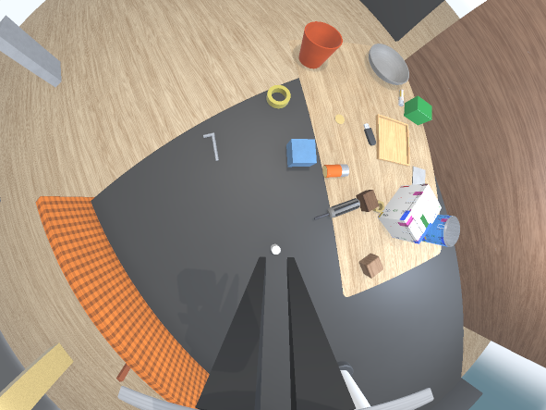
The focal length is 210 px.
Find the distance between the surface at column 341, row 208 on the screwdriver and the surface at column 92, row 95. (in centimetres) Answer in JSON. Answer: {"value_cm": 186}
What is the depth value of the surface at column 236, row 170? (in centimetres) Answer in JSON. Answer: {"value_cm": 41.1}
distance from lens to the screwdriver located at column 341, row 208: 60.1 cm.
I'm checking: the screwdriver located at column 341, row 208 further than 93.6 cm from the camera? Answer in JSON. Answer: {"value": false}
